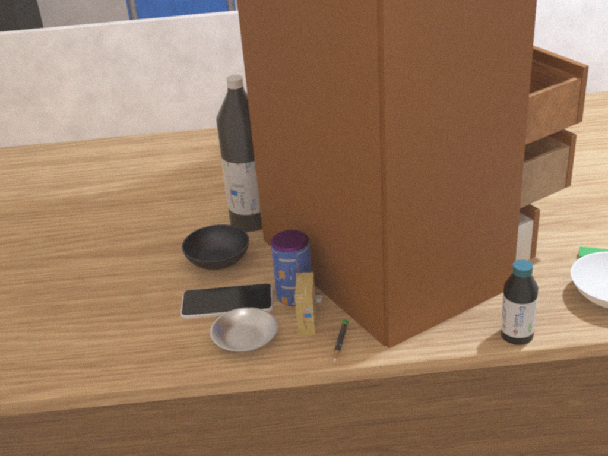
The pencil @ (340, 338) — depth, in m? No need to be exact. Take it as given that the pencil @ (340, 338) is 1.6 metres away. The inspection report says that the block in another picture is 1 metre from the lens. 1.6 metres
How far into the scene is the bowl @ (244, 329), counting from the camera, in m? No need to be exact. 1.7 metres
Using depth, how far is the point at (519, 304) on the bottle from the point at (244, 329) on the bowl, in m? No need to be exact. 0.5 metres
